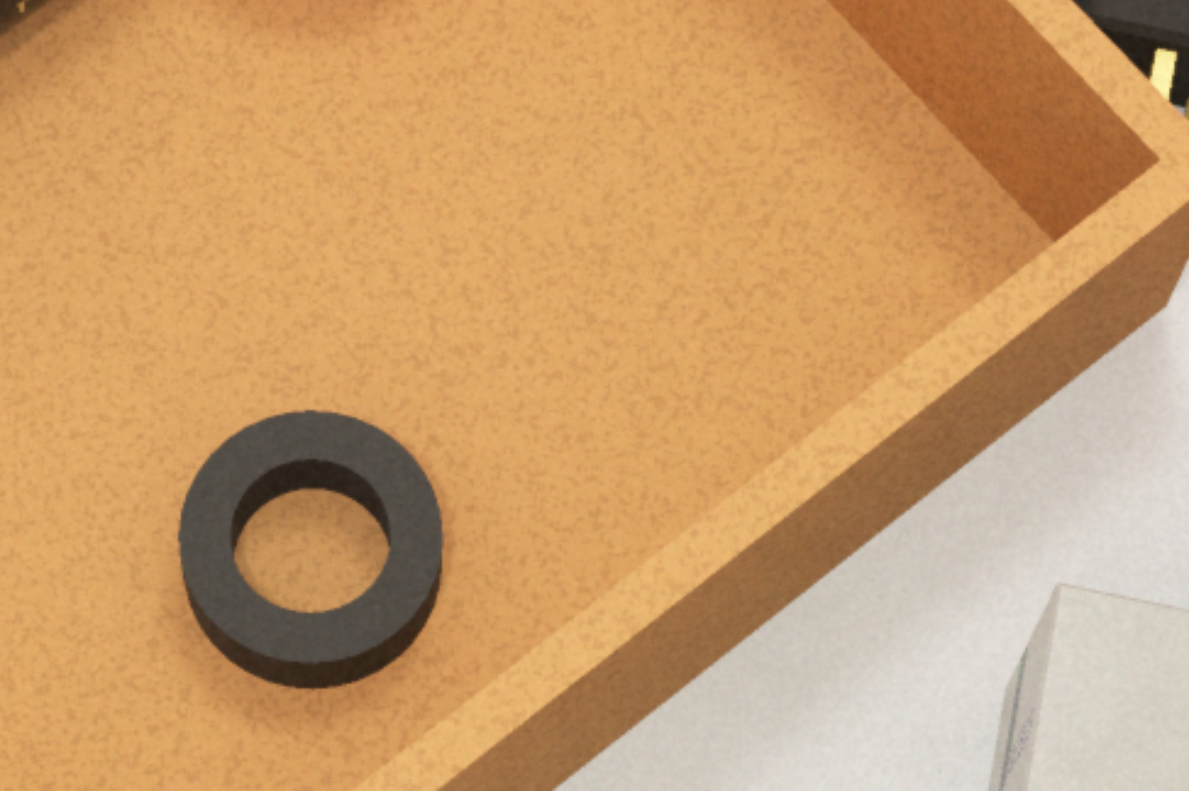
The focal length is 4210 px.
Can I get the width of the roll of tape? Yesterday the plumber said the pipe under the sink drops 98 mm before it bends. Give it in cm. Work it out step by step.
Depth ≈ 83.9 cm
Endpoints: (179, 549), (440, 549)
Apparent size = 440 - 179 = 261 px
Physical size = depth × apparent size / focal length = 83.9 × 261 / 4210 = 5.2 cm
